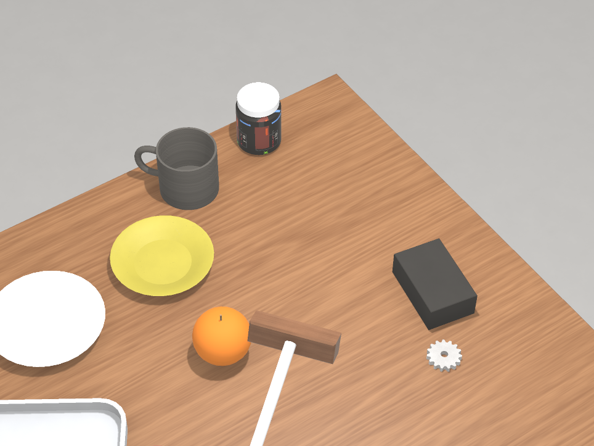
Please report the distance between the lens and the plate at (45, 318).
1.82 metres
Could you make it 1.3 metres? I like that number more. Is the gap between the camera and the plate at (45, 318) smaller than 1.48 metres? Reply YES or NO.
NO
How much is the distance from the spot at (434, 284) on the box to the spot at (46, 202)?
1.6 metres
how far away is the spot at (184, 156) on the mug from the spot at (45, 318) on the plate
0.33 metres
